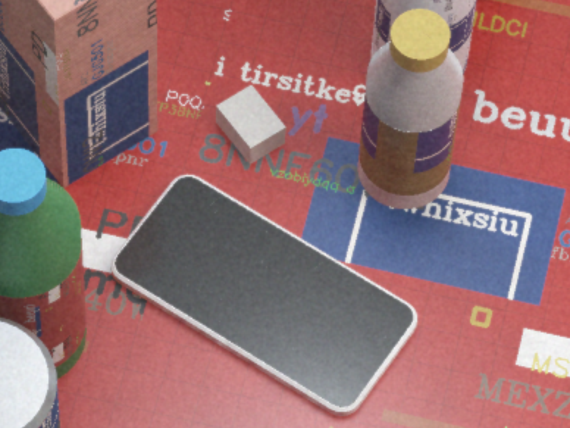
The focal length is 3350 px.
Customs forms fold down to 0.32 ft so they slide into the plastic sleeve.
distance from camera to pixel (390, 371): 6 ft
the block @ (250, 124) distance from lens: 6 ft
